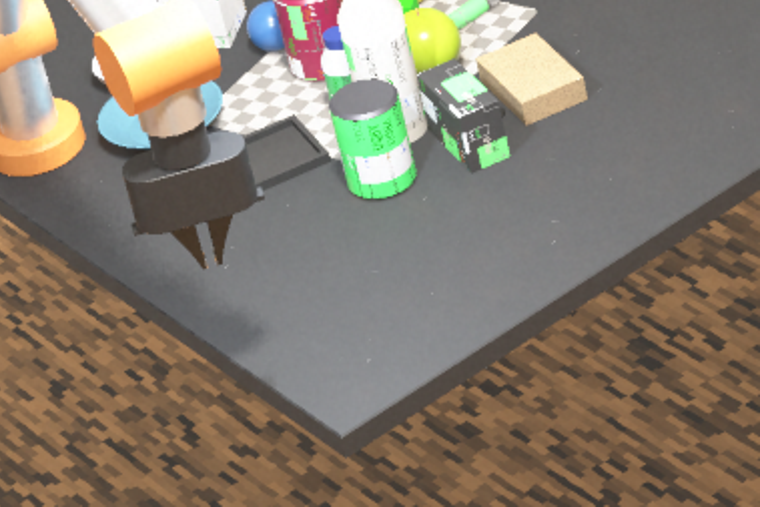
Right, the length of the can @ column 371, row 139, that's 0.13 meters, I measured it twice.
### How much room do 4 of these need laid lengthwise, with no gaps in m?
0.52 meters

